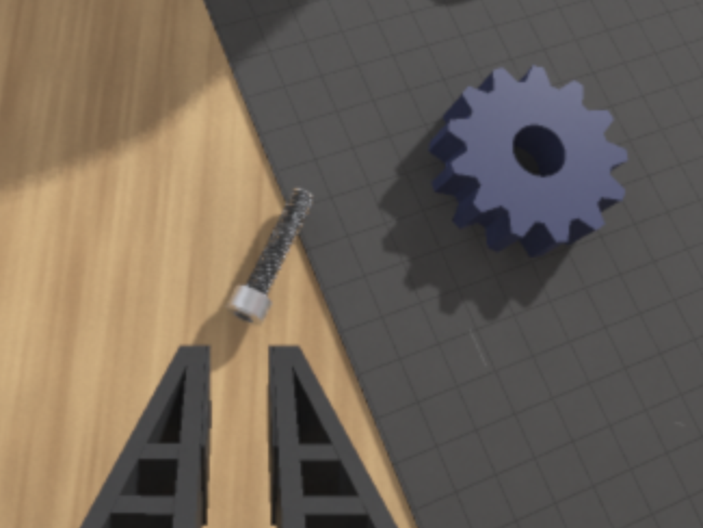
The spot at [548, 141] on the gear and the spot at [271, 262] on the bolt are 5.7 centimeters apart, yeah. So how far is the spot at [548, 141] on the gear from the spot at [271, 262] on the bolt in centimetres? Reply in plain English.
Measured in 3D, the distance from the spot at [548, 141] on the gear to the spot at [271, 262] on the bolt is 5.7 centimeters.
